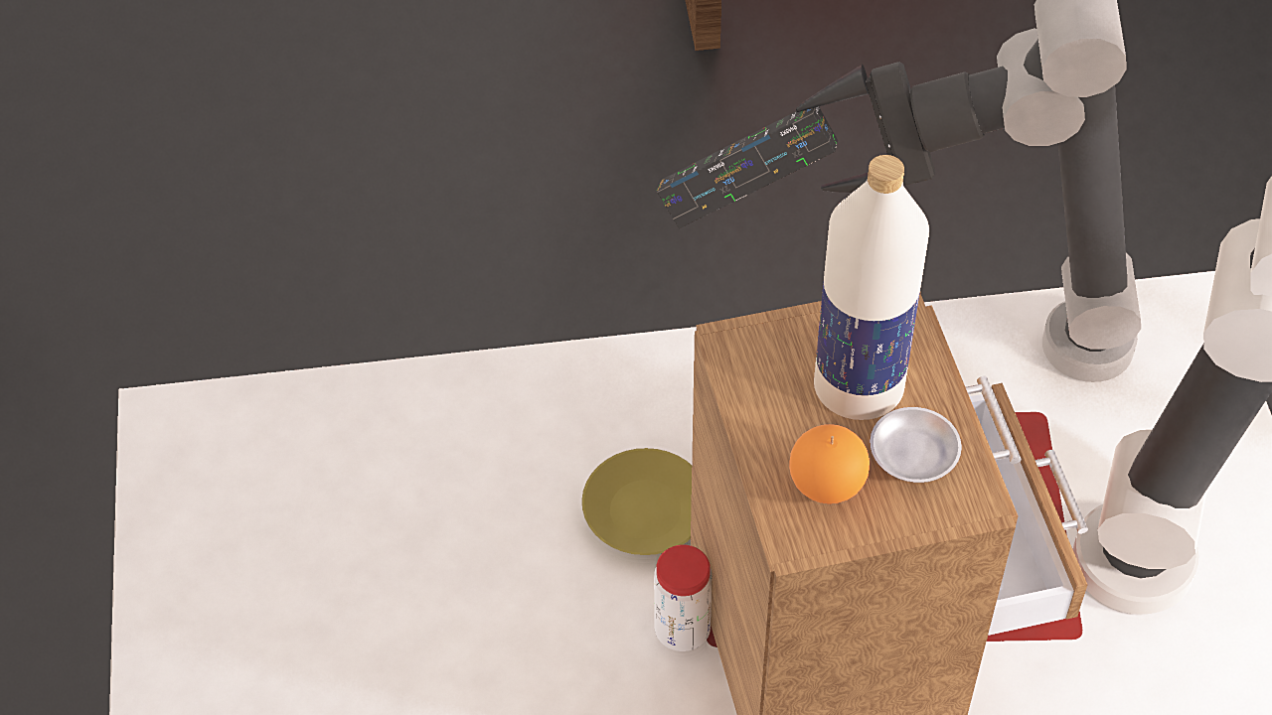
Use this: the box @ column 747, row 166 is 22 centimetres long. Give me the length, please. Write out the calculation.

Physical span = 22.0 cm (given)
So the length is 22.0 cm.
